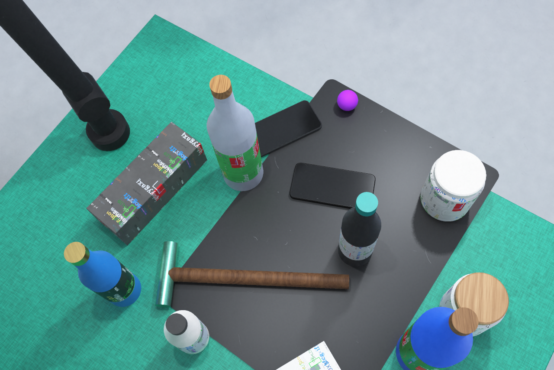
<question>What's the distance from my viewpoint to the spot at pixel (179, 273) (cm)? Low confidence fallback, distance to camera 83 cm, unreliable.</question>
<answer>99 cm</answer>
